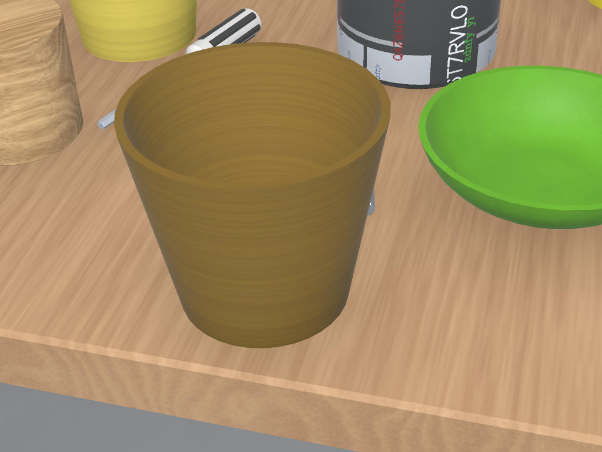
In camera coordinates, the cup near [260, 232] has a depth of 30.8 centimetres.
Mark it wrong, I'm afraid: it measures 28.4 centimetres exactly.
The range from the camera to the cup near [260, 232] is 28.4 centimetres.
